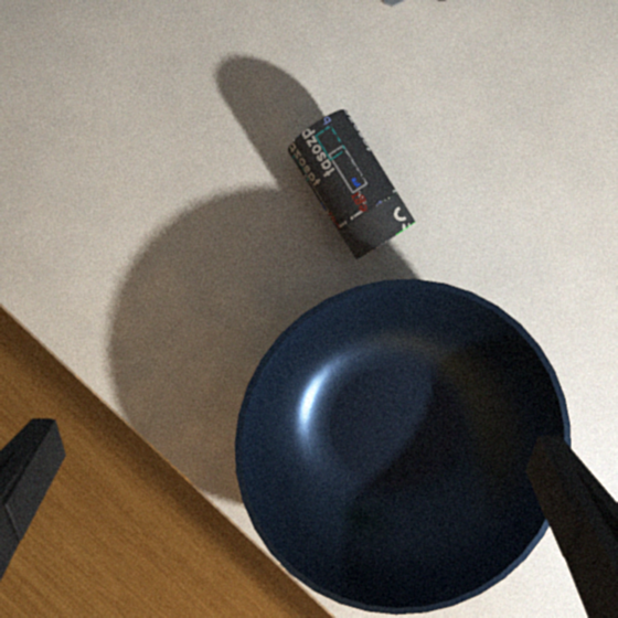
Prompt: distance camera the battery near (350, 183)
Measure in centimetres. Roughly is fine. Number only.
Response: 23

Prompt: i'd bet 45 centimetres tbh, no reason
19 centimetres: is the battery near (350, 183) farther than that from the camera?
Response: yes

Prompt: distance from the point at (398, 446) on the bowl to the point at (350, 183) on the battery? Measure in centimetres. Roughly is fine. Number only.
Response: 13

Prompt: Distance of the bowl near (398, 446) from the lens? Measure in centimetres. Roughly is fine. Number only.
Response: 27

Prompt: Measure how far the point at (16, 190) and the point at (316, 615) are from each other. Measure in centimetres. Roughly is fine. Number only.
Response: 55

